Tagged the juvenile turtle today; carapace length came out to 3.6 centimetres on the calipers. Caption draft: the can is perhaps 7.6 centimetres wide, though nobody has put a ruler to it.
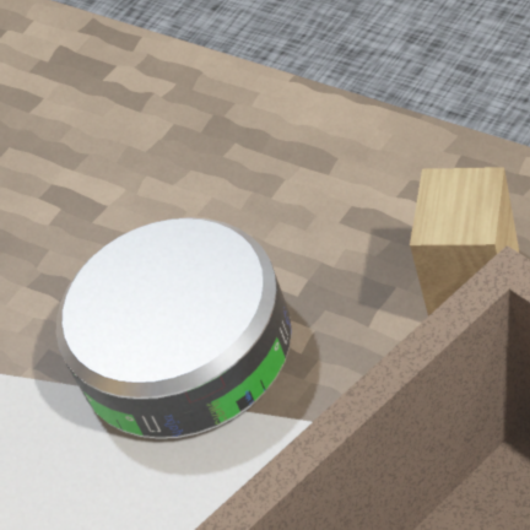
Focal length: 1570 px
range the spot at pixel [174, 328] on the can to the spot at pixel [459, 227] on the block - 11.1 centimetres
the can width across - 8.2 centimetres
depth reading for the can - 57.5 centimetres
